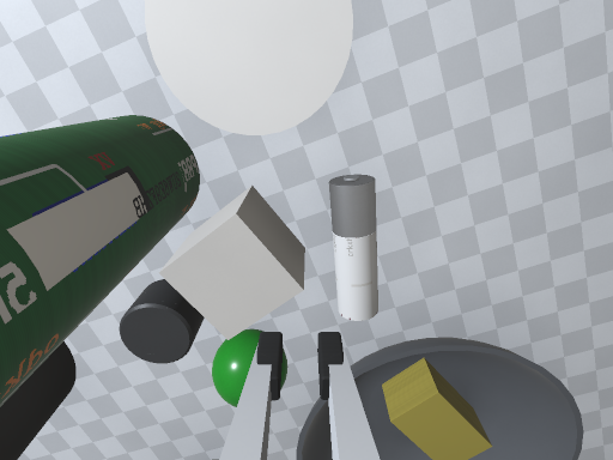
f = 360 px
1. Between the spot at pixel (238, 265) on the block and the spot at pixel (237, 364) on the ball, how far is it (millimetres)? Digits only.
60
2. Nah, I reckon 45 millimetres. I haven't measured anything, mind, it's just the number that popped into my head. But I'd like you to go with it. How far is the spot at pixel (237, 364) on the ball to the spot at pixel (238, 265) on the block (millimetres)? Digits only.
60
